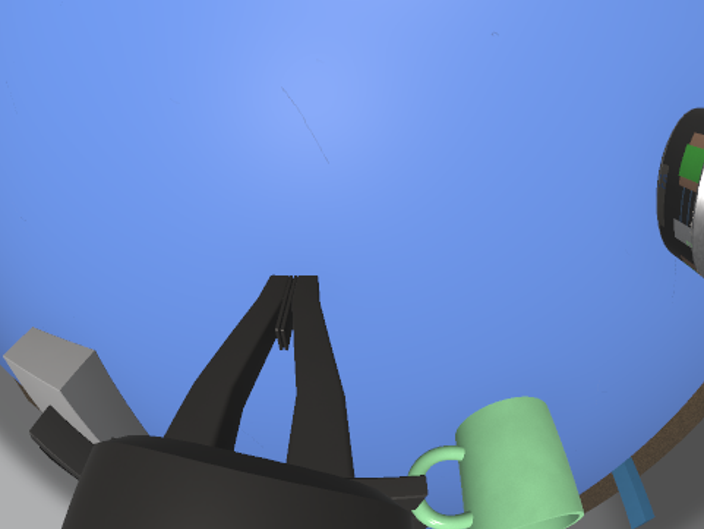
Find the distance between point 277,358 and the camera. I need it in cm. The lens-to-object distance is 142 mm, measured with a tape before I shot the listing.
Based on your figure, 14.2 cm.
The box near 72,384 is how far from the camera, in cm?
The camera is 13.9 cm from the box near 72,384.
